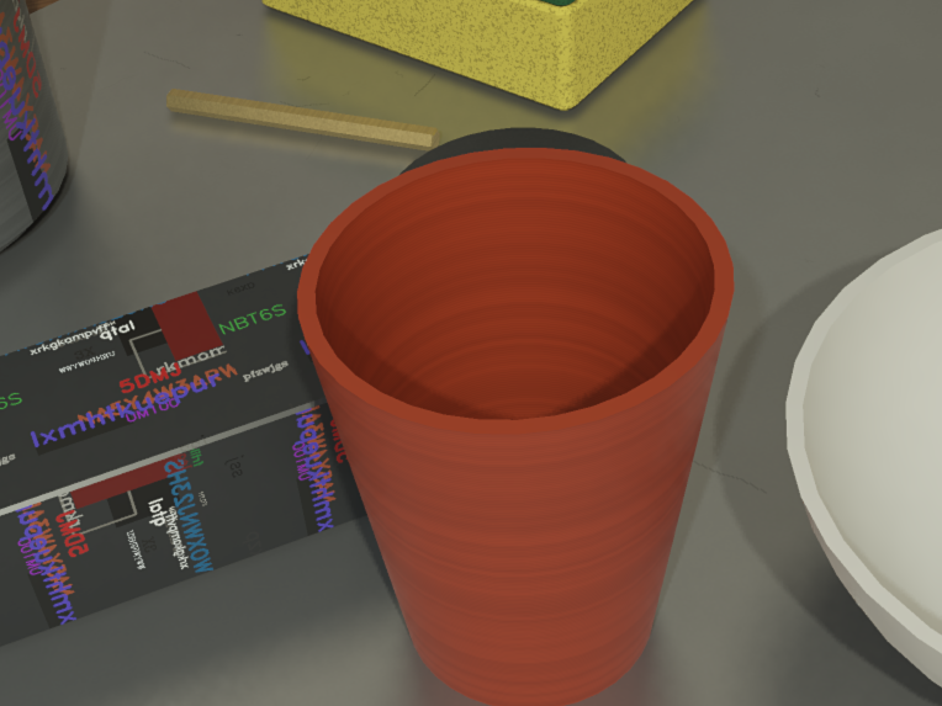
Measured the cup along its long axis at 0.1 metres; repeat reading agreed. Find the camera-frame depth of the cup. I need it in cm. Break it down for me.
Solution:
Real size = 10.0 cm (as stated)
Edge pixels: (424, 663), (550, 149)
Size in the image = sqrt((550 - 424)**2 + (663 - 149)**2) = 529 px
Focal length ~ 1630 px
Distance from the camera = focal length * real size / size in the image = 1630 * 10.0 / 529 = 30.8 cm
